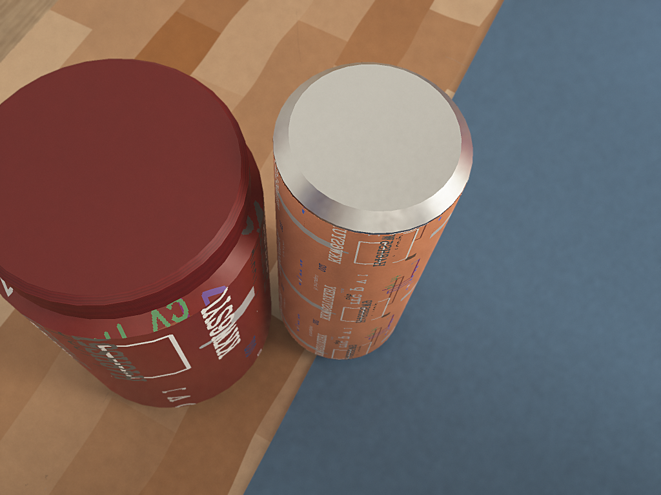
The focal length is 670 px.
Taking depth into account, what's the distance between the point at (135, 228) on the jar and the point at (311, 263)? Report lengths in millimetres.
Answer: Somewhere around 52 mm.
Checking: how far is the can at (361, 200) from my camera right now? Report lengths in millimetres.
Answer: 164 mm.
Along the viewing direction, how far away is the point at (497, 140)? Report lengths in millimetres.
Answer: Roughly 335 mm.
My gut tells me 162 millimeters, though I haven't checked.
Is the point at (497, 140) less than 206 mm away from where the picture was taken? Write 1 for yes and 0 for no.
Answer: 0
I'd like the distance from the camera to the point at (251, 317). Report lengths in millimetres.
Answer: Maybe 229 mm.
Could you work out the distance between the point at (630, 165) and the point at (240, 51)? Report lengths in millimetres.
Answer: I get 207 mm.
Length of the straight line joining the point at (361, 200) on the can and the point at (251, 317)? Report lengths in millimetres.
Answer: Roughly 82 mm.
